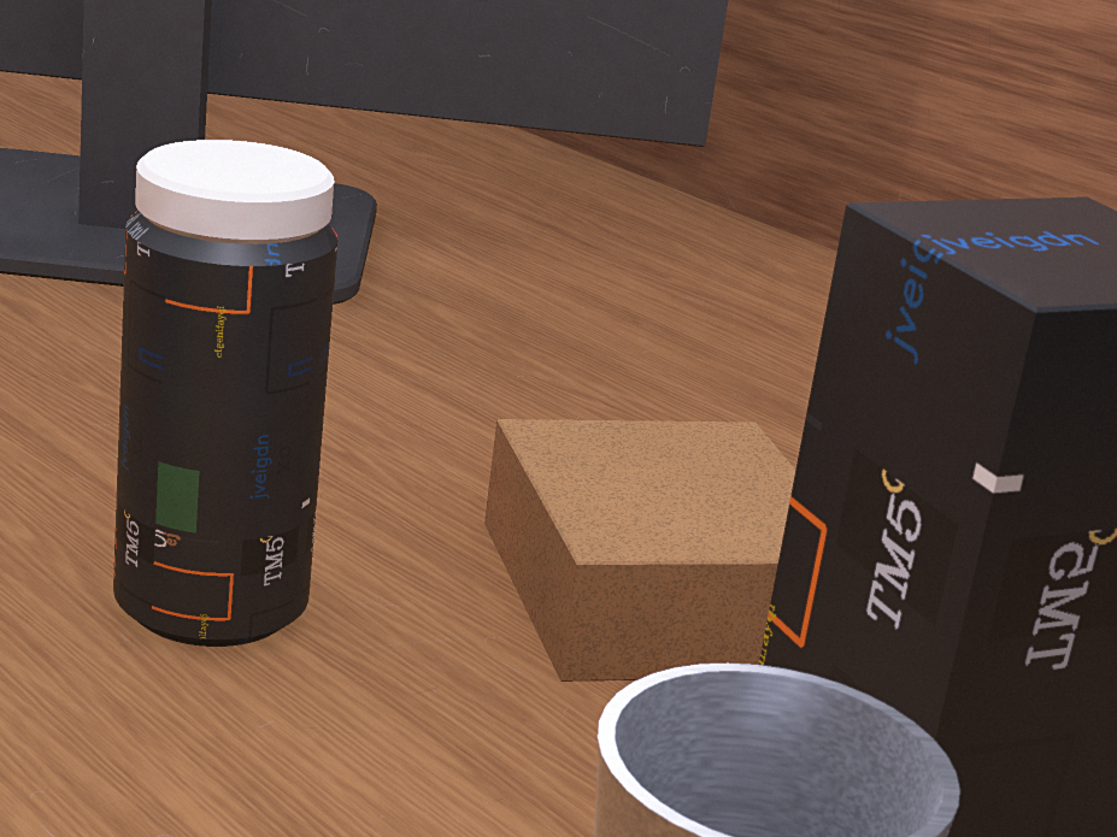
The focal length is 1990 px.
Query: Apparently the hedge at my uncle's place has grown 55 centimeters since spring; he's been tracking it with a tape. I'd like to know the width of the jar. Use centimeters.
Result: 6 centimeters
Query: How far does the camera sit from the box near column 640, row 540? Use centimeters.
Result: 62.4 centimeters
